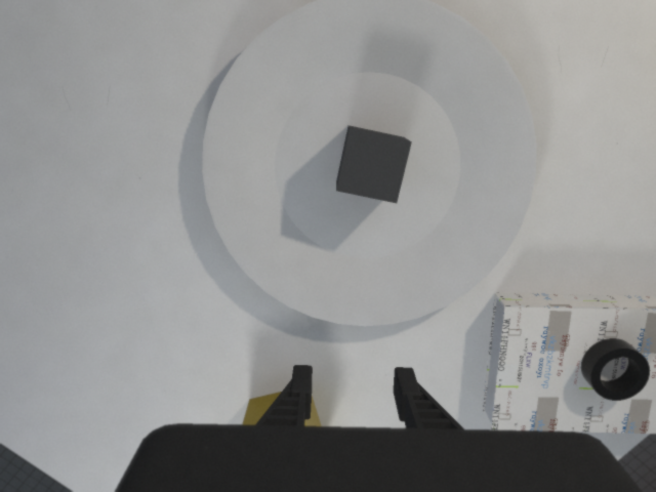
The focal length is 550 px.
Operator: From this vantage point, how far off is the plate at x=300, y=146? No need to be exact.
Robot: Approx. 45 cm
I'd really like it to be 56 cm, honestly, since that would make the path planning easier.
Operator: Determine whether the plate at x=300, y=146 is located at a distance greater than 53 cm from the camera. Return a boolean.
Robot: False
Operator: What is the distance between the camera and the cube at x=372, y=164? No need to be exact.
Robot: Approx. 40 cm
